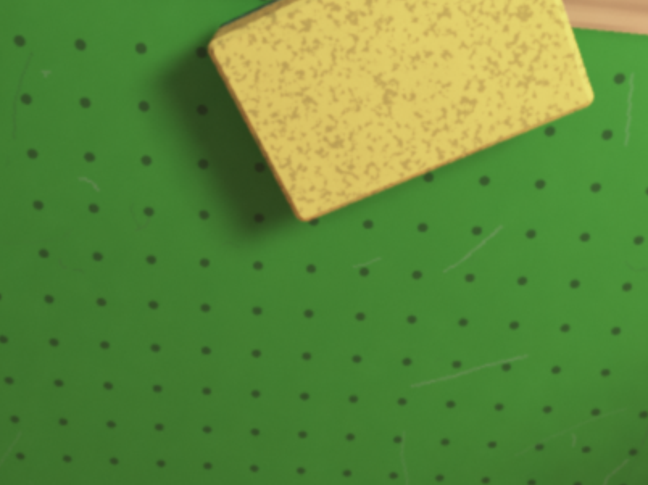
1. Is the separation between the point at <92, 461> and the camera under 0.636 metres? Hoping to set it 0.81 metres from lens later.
Yes.
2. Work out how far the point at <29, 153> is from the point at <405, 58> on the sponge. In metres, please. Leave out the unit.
0.139
